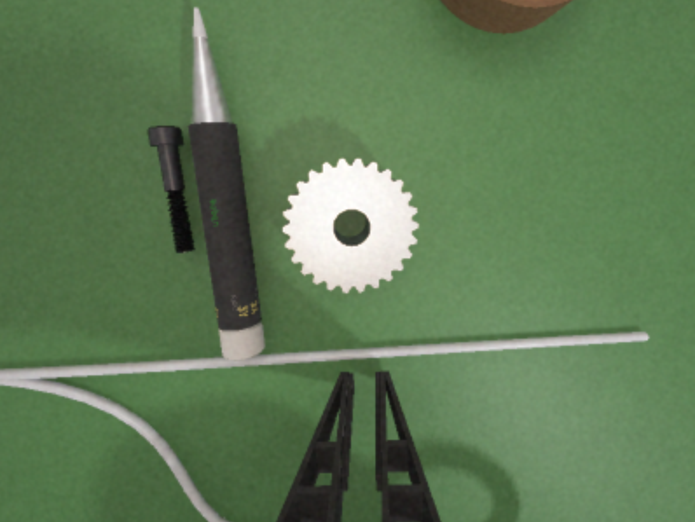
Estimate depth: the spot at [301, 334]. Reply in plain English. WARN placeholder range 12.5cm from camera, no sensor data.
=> The distance between the lens and the spot at [301, 334] is 13.7cm.
